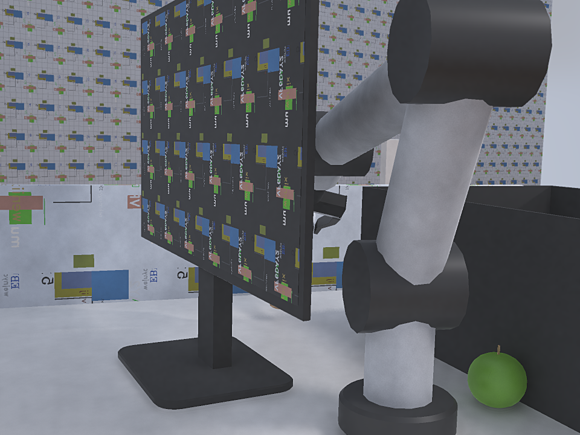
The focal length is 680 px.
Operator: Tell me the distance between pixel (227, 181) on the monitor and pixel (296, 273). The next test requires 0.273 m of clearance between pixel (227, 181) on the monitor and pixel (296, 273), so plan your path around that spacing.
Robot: 0.184 m
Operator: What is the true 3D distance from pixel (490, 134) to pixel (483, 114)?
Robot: 5.259 m
